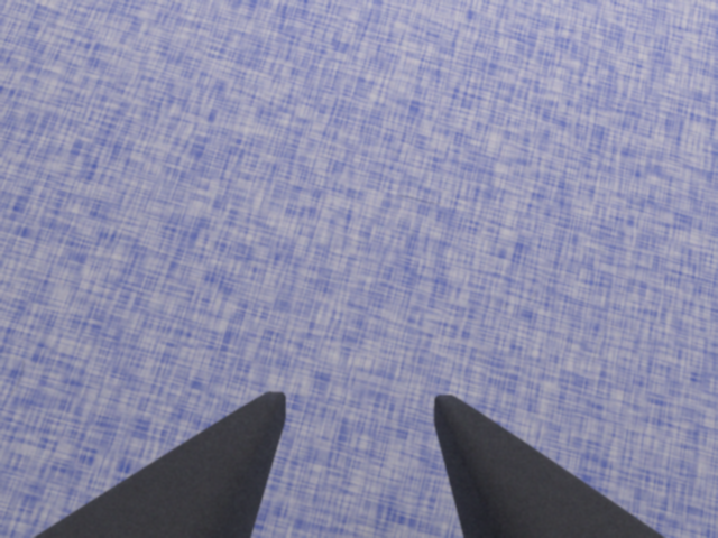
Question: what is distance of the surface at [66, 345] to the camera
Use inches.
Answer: roughly 8 inches

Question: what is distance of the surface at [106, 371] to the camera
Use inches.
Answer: roughly 8 inches

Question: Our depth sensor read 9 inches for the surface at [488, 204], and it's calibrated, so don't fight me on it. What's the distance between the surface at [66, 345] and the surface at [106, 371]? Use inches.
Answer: roughly 0.7 inches

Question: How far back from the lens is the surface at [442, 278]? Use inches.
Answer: roughly 8.7 inches

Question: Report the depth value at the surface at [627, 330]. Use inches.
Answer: roughly 8.8 inches

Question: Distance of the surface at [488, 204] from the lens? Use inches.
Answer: 9 inches

